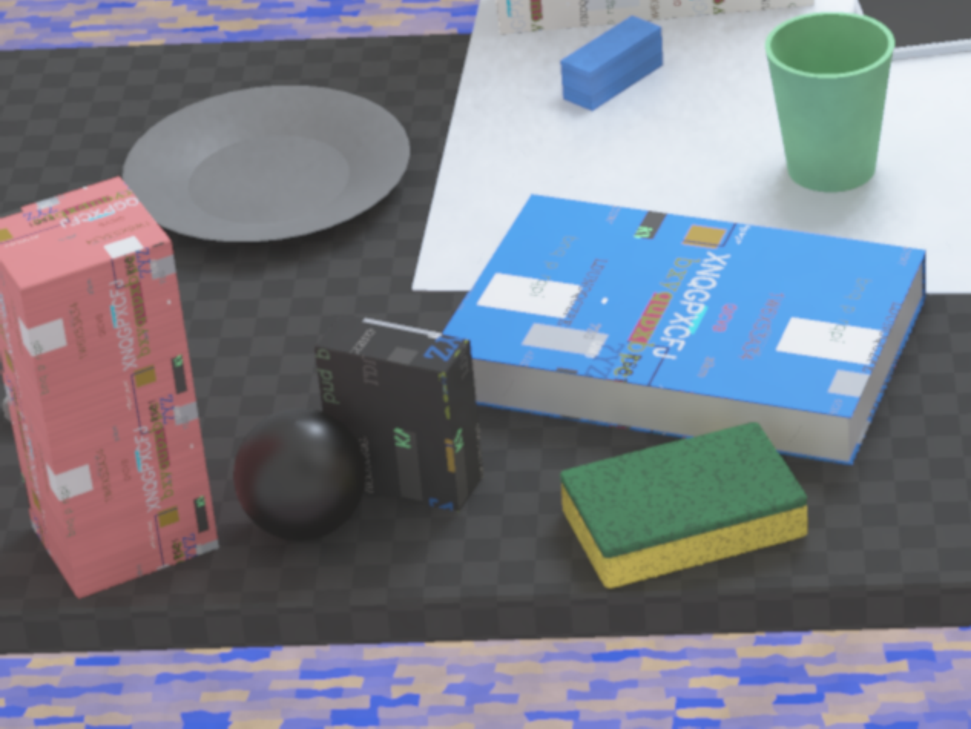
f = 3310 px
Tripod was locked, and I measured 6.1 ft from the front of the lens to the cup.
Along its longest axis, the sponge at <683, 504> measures 0.4 ft.
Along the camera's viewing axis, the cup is 6.1 ft out.
